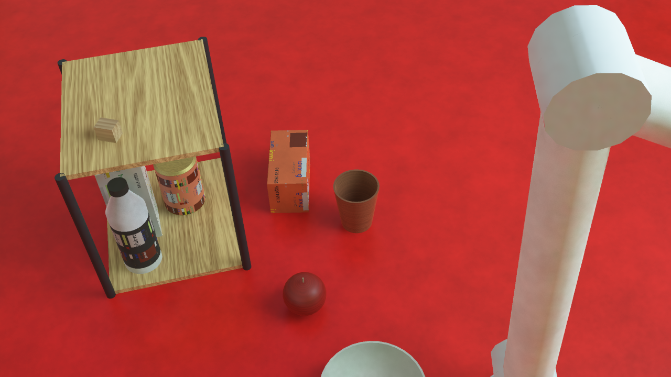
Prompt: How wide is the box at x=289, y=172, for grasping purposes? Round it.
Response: around 3 inches

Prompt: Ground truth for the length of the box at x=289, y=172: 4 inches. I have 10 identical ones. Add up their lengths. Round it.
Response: 40 inches

